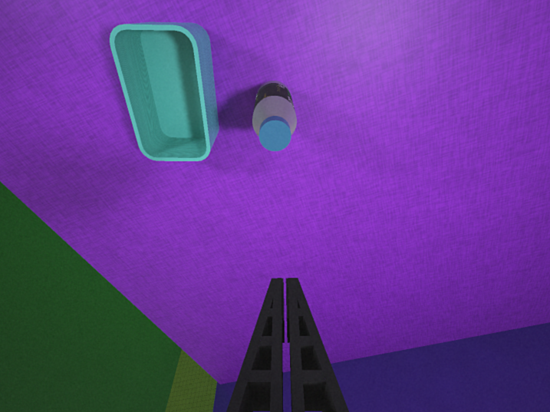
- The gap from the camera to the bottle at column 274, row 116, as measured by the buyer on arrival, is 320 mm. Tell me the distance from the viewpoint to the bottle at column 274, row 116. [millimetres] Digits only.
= 320
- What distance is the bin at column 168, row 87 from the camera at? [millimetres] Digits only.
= 437
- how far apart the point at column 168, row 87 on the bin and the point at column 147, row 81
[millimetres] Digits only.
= 30
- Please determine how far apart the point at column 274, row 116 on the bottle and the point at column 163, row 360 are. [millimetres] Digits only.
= 2988
